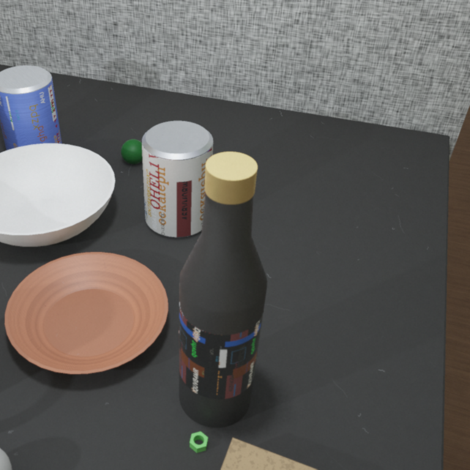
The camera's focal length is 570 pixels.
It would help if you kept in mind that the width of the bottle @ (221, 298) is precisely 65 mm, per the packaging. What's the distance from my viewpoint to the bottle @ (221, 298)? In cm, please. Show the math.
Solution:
Real size ≈ 6.5 cm (your figure)
Edges: (179, 289), (266, 289)
Apparent size = 266 − 179 = 87 px
Distance from the camera = focal length × real size ÷ apparent size = 570 × 6.5 ÷ 87 = 42.6 cm
